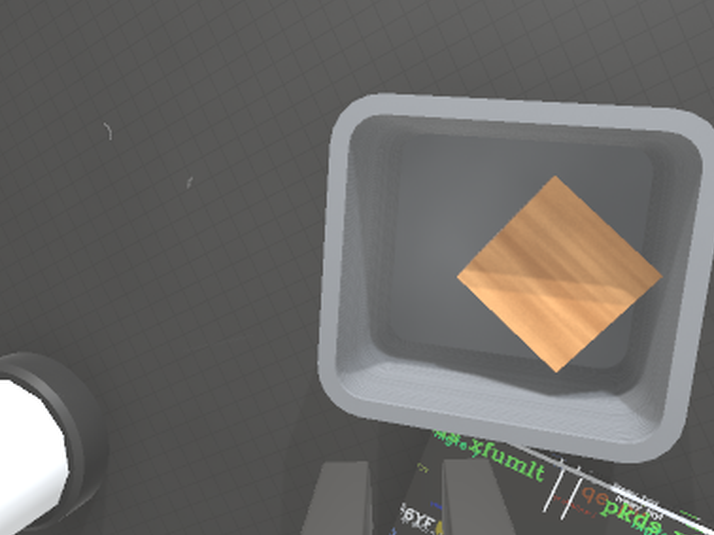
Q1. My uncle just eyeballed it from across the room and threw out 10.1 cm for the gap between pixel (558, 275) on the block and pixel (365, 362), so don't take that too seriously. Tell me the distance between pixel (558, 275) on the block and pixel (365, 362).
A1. Straight line: 7.5 cm.

